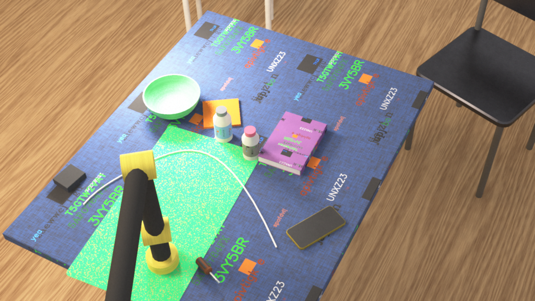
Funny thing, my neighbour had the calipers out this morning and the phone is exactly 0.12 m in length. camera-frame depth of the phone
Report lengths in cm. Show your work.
True span ≈ 12.0 cm, as given
Opposite edges: (292, 241), (338, 213)
Span in the image = √((338 − 292)² + (241 − 213)²) = 54 px
Focal length ≈ 720 px
Depth = focal length × true span ÷ span in the image = 720 × 12.0 ÷ 54 = 160.0 cm
